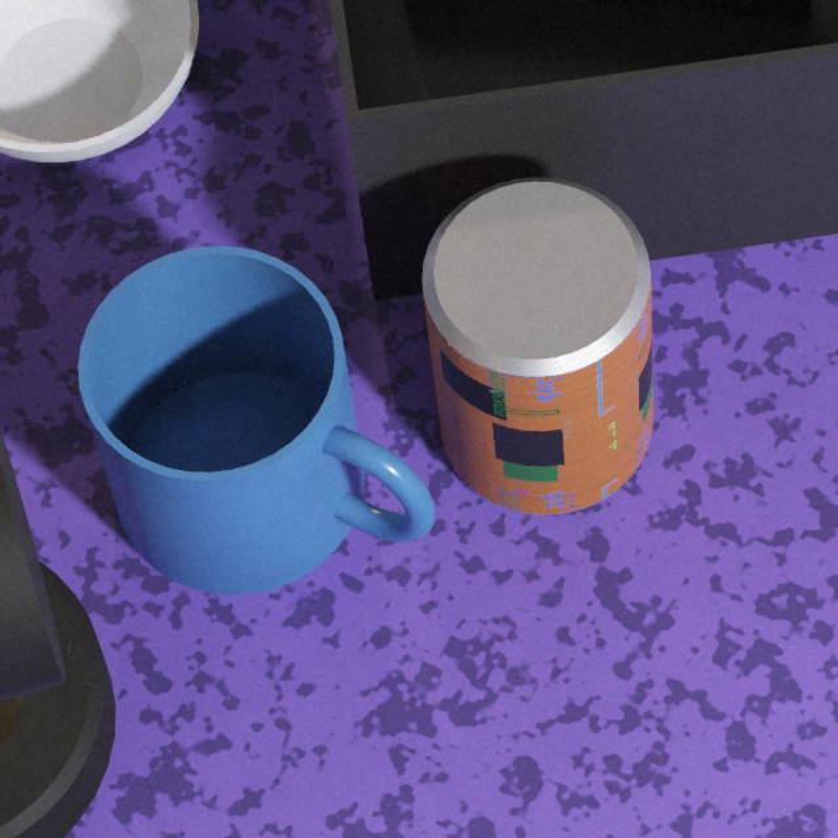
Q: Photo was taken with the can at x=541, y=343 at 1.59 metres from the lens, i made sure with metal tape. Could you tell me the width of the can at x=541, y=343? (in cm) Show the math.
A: Distance: about 159.0 cm (as stated)
Opposite edges: (431, 350), (651, 341)
Size in pixels = sqrt((651 - 431)^2 + (350 - 341)^2) = 220 px
Focal length: about 3780 px
True size = distance * size in pixels / focal length = 159.0 * 220 / 3780 = 9.3 cm
